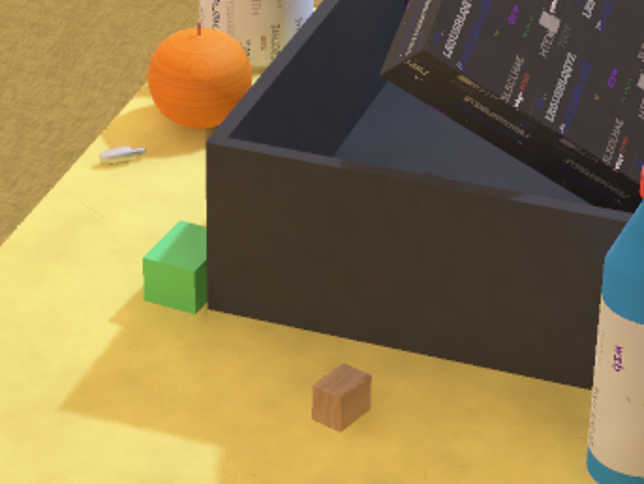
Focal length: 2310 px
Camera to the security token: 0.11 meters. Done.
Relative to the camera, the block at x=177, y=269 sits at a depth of 1.43 meters.
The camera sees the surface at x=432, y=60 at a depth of 1.32 meters.
